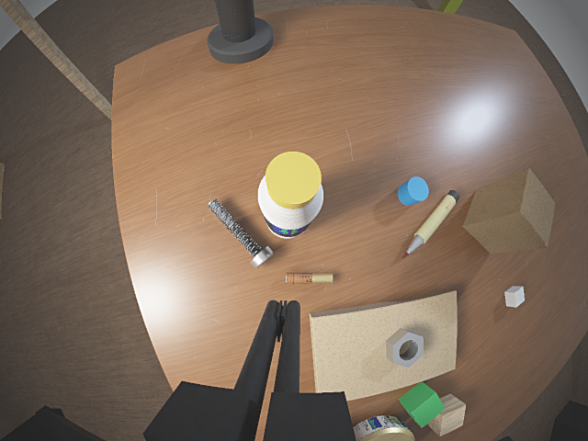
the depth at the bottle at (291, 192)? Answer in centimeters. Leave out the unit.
13.1
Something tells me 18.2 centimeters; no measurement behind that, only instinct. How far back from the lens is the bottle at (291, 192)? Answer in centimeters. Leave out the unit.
13.1
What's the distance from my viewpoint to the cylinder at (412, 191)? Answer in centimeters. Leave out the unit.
23.4
